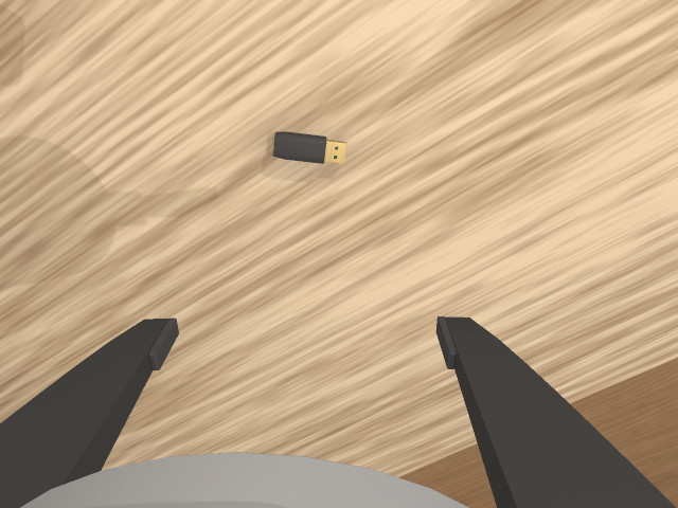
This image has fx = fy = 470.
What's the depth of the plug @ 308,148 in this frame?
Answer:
26.8 centimetres
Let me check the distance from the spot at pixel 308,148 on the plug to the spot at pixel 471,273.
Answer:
14.2 centimetres
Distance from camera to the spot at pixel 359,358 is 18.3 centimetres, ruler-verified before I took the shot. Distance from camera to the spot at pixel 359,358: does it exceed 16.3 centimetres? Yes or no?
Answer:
yes
